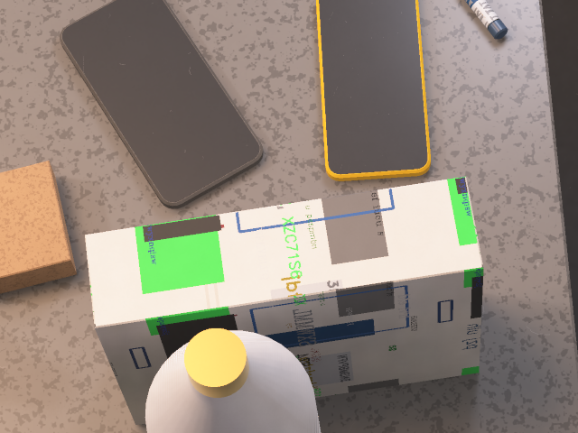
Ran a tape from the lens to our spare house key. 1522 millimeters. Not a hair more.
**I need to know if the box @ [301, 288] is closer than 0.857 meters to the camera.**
no

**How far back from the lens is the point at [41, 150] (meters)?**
1.398 meters, roughly.

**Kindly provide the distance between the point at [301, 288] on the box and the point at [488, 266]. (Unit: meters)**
That's roughly 0.22 meters.

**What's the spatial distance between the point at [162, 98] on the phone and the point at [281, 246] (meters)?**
About 0.261 meters, straight-line.

